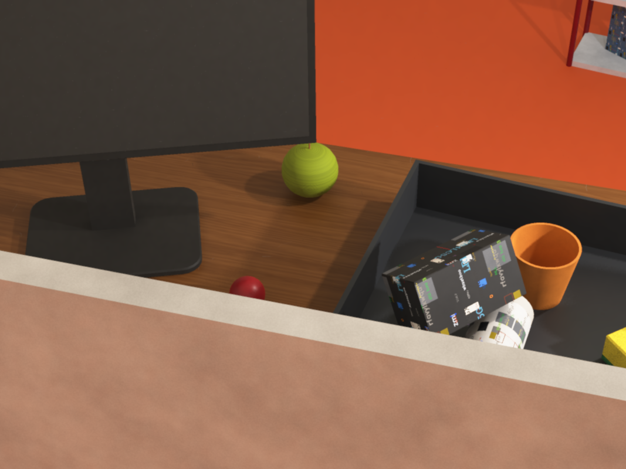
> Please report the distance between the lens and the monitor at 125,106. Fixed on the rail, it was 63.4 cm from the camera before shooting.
63.4 cm
